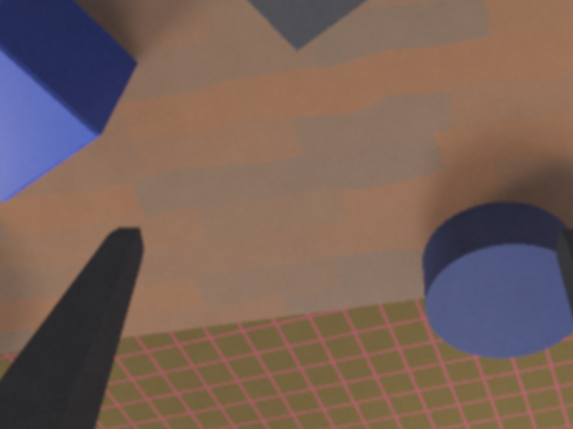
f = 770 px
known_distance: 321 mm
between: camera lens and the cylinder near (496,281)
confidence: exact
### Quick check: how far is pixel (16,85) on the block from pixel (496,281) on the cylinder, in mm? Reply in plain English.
199 mm

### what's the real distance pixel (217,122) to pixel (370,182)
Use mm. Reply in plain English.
It comes to 69 mm.

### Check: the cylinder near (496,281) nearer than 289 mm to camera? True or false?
False

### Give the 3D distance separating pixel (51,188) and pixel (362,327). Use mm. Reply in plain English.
Straight line: 160 mm.

